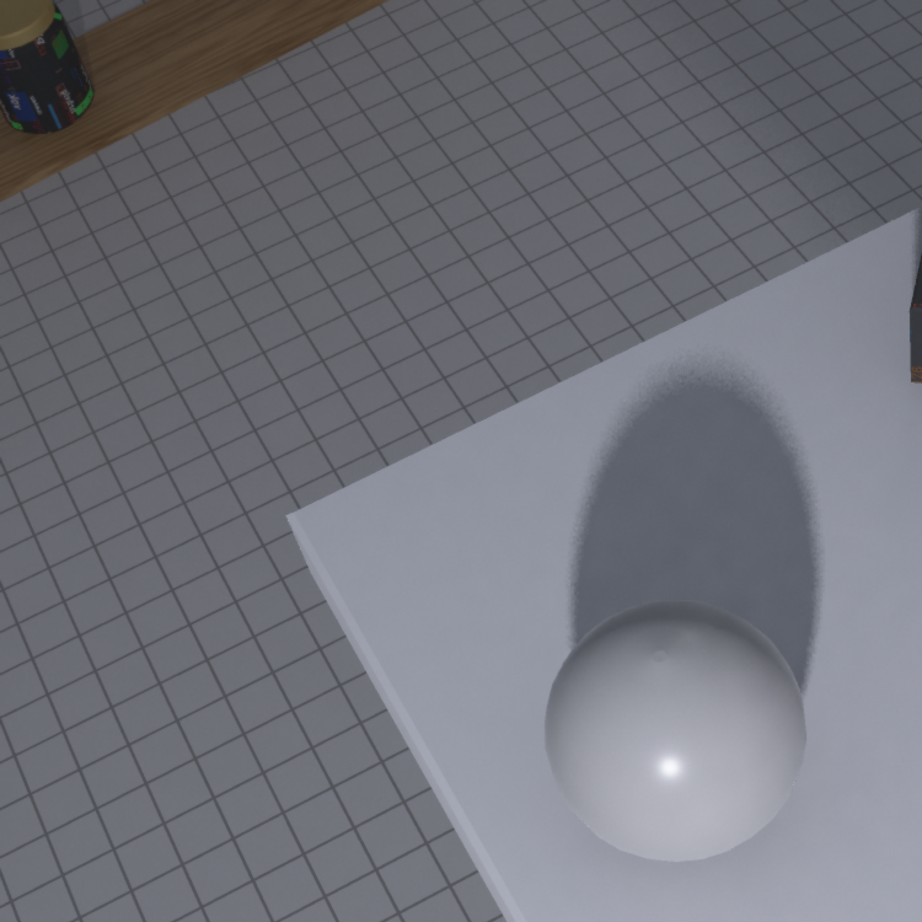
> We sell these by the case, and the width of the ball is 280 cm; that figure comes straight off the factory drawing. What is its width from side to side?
280 cm can't be right. It looks like about 5.5 cm.
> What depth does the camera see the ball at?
39.9 cm
